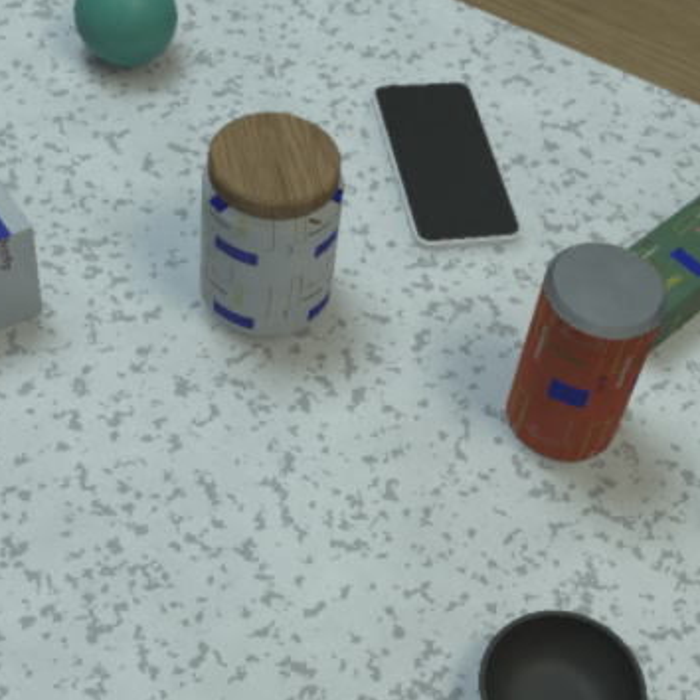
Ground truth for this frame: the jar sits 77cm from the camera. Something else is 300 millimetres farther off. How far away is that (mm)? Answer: 1070 millimetres
